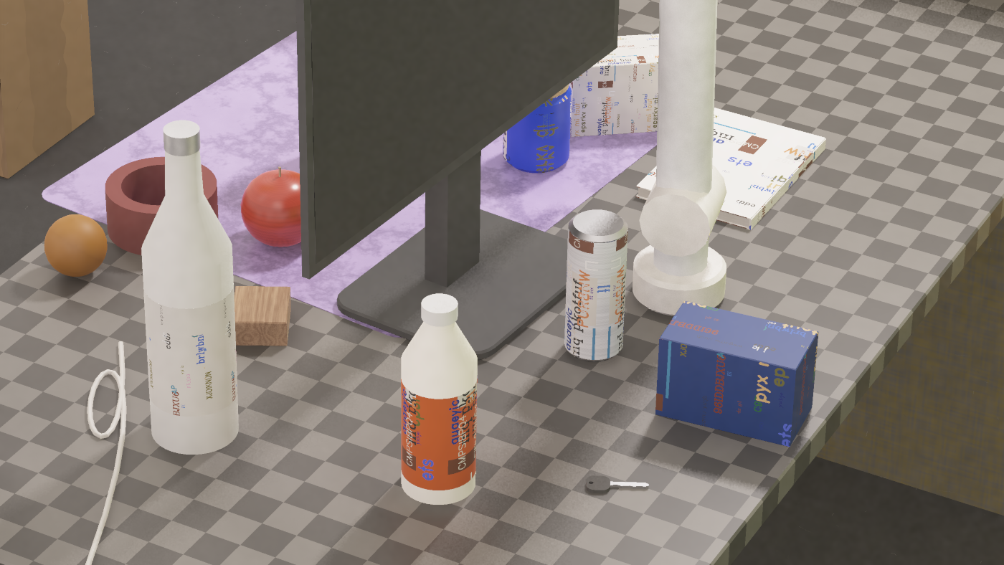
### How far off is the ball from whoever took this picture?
Maybe 2.84 meters.

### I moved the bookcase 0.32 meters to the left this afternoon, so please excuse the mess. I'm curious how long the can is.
0.14 meters end to end.

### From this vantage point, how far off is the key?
Looks like 2.61 meters.

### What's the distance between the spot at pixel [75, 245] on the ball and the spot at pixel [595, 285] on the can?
Straight line: 0.49 meters.

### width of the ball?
I'd put it at 0.06 meters.

